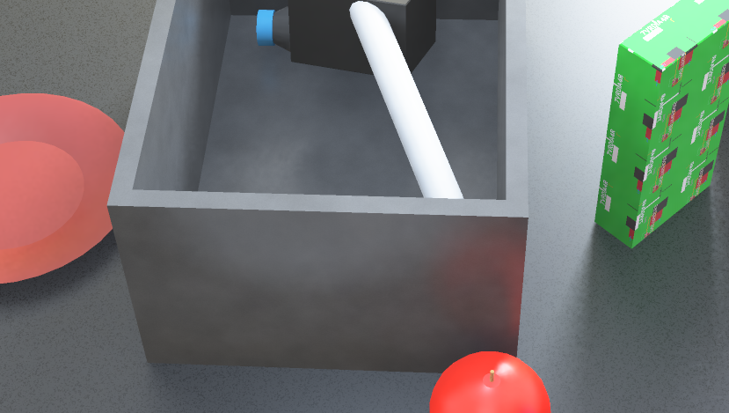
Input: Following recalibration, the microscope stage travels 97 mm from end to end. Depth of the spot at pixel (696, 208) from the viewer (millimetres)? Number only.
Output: 1088
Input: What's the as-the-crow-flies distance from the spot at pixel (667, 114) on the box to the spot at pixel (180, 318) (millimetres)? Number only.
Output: 359
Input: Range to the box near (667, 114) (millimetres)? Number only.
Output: 970
